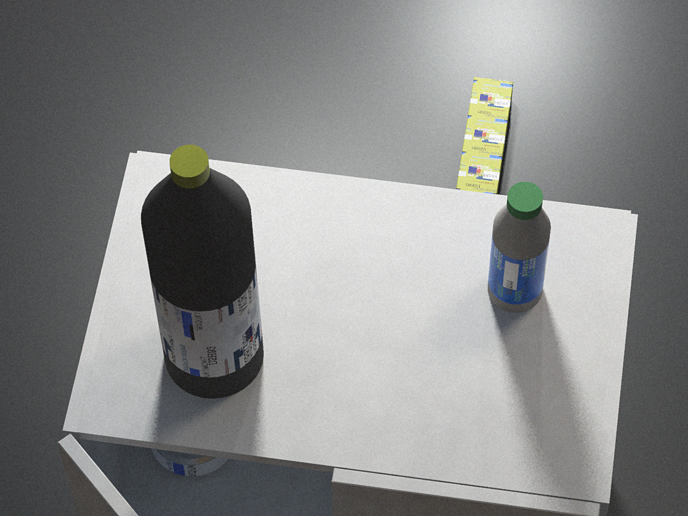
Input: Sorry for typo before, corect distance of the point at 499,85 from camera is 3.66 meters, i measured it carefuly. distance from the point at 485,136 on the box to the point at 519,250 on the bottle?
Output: 1.02 meters
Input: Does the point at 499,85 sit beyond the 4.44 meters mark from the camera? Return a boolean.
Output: false
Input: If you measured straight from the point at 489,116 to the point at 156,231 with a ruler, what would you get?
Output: 1.32 meters
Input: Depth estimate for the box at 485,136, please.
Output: 3.61 meters
